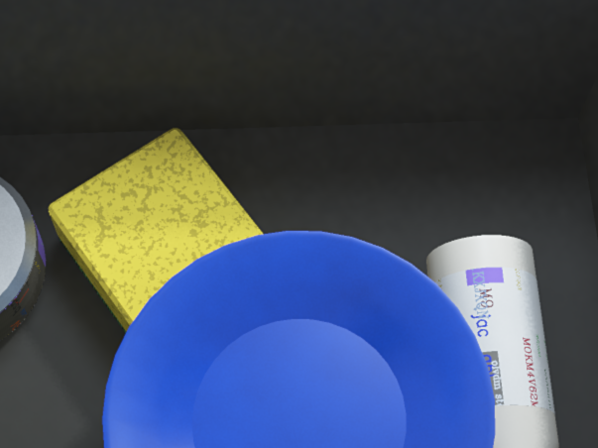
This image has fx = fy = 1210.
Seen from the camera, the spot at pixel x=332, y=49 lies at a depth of 54.3 centimeters.
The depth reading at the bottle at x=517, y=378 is 50.5 centimeters.
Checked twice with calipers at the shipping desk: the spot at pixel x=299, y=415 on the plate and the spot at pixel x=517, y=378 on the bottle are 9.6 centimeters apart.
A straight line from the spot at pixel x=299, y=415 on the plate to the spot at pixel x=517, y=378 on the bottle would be 9.6 centimeters long.
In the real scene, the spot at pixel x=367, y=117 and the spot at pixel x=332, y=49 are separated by 6.9 centimeters, point to point.
